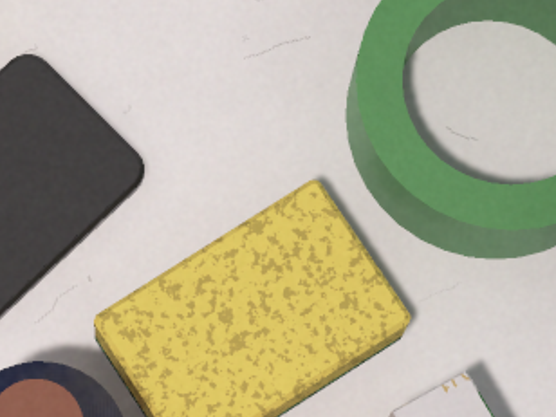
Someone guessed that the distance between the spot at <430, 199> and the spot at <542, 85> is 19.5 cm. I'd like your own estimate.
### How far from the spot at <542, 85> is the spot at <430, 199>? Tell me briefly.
8.8 cm

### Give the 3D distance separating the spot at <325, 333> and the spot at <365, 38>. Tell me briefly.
My estimate is 10.7 cm.

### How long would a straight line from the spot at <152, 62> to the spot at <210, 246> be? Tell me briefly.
roughly 8.7 cm

